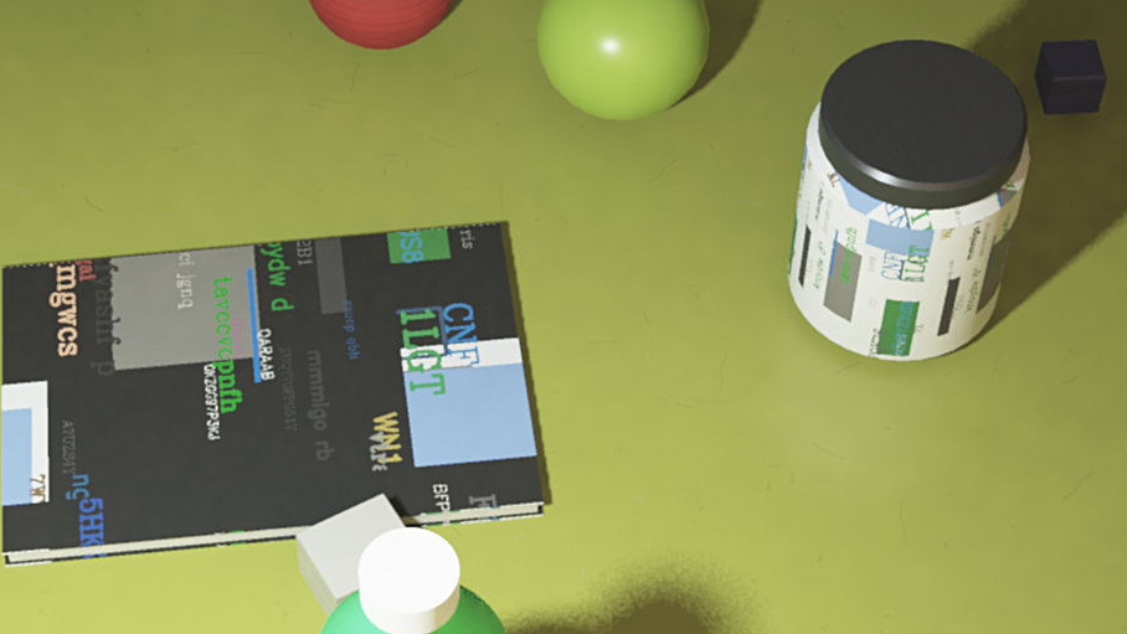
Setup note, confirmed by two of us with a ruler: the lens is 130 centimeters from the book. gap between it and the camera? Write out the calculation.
Depth ≈ 130.0 cm (your figure)
No estimate is needed, so the answer is 130.0 cm.
